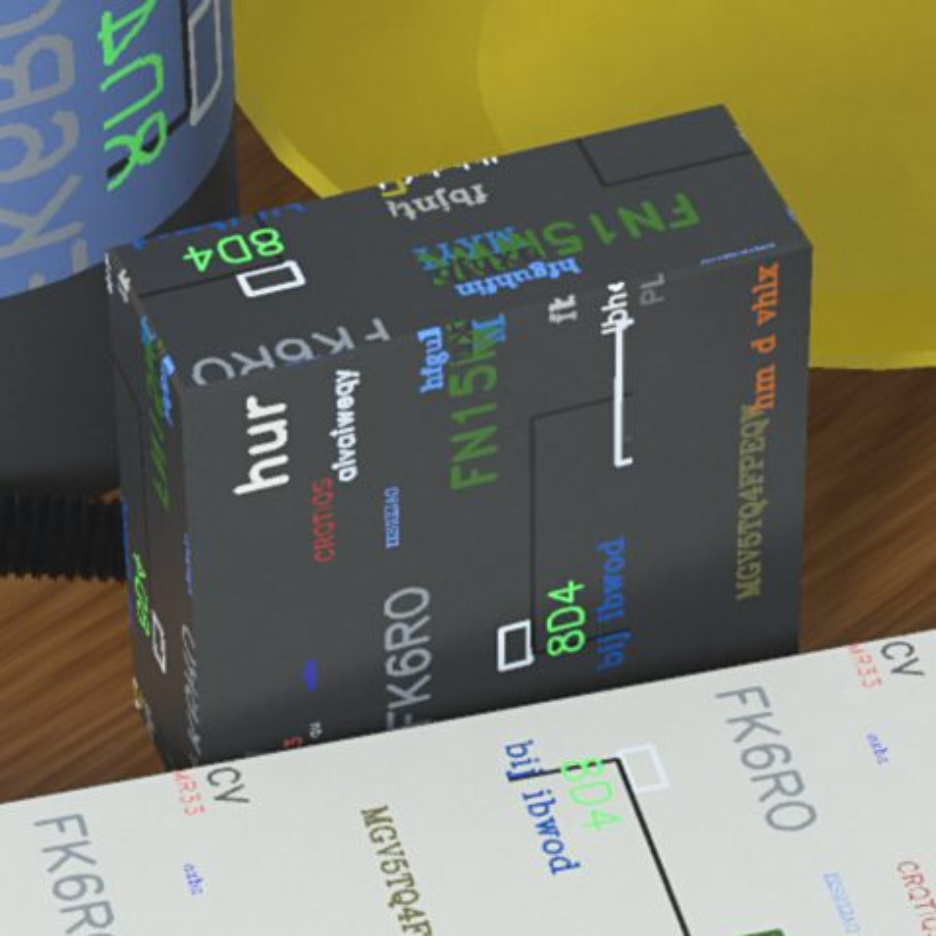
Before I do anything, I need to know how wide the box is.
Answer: 3.4 in
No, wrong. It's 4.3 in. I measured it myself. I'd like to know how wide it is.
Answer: 4.3 in
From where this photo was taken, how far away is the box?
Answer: 38.5 in
